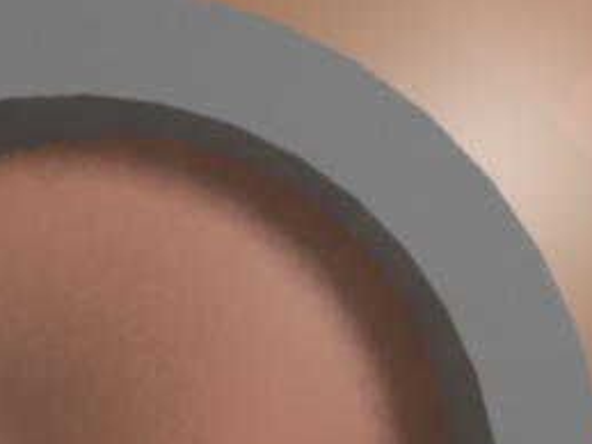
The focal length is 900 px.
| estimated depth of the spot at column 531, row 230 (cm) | 10.8 |
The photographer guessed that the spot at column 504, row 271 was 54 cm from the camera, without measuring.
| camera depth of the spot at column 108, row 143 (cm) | 10.6 |
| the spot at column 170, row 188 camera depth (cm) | 10.6 |
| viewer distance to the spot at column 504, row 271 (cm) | 8.3 |
